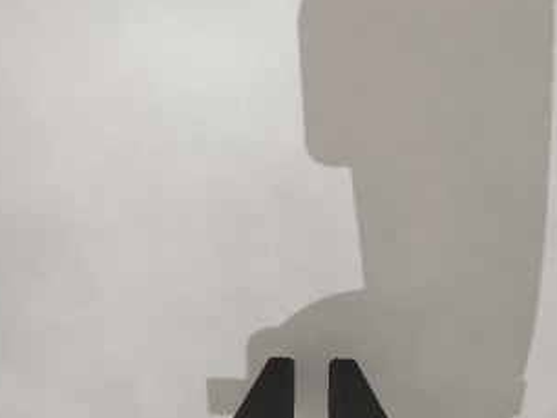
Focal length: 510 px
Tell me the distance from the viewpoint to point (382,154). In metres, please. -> 0.127 m.
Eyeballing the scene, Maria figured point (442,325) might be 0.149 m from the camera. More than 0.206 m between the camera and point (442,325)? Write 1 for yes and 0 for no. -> 0
